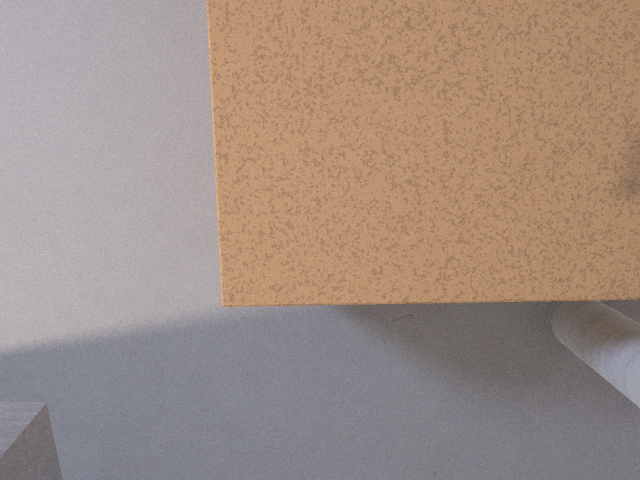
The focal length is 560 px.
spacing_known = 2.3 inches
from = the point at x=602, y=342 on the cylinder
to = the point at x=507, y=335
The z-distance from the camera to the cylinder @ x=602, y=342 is 9.5 inches.
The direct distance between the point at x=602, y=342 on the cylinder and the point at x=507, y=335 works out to 2.3 inches.
